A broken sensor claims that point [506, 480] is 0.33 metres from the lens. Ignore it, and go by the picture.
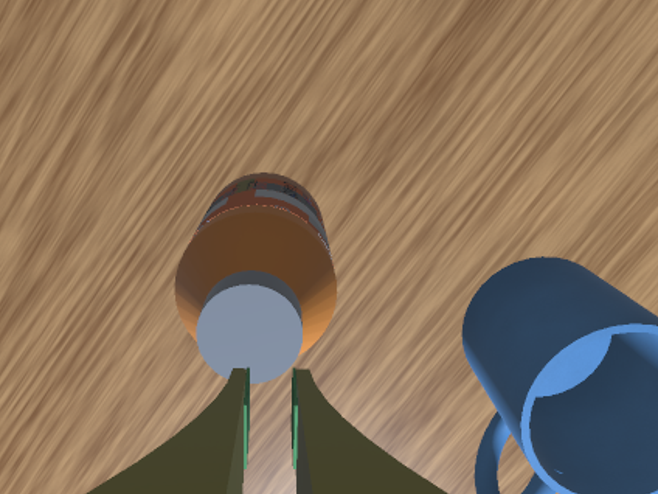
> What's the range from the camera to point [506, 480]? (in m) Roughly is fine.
It's about 0.34 metres away.
